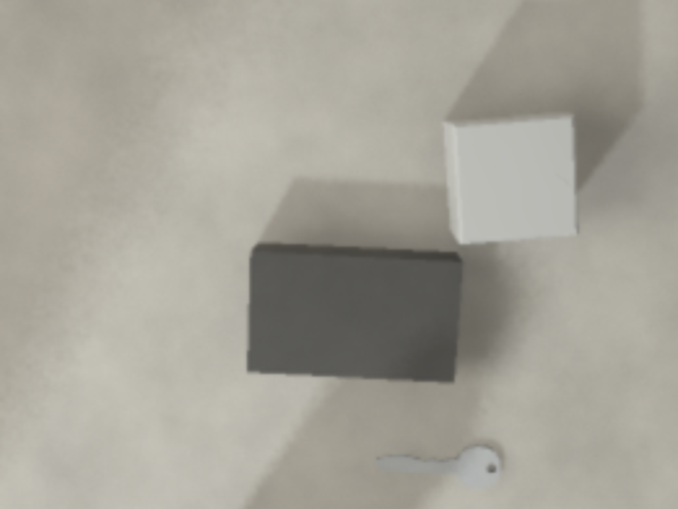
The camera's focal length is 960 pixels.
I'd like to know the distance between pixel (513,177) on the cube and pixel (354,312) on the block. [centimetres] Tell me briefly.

roughly 7.9 cm

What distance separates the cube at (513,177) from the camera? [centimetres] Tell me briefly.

About 34 cm from the camera.

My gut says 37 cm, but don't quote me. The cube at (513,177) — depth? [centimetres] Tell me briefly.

It's 34 cm away.

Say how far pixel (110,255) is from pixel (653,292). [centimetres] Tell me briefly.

Roughly 22.1 cm in a straight line.

